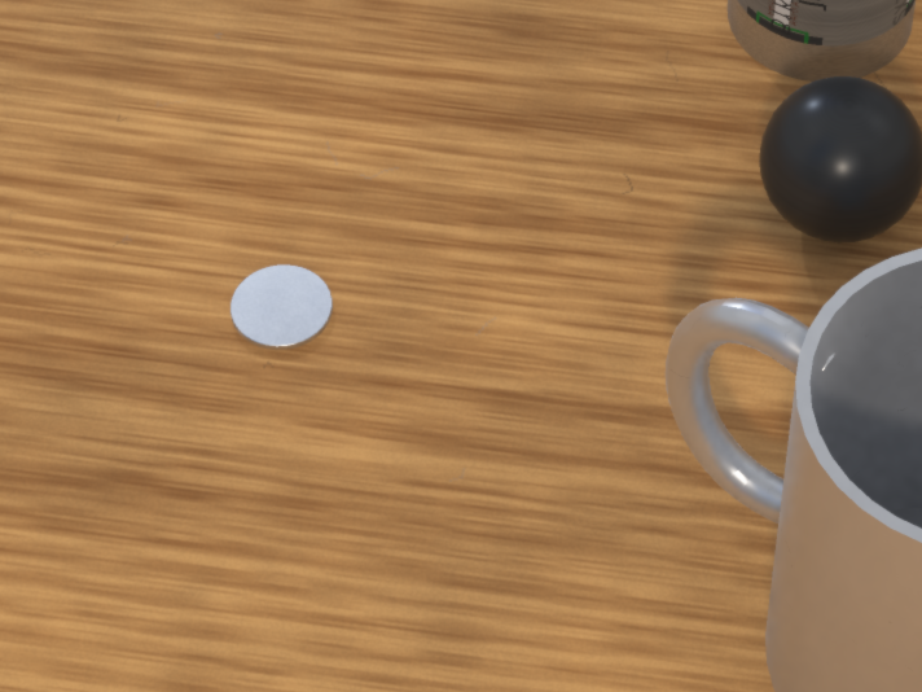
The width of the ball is 42 millimetres.
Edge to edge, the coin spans 26 millimetres.
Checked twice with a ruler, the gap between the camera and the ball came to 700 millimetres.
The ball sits 700 millimetres from the camera.
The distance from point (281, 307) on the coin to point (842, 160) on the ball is 147 millimetres.
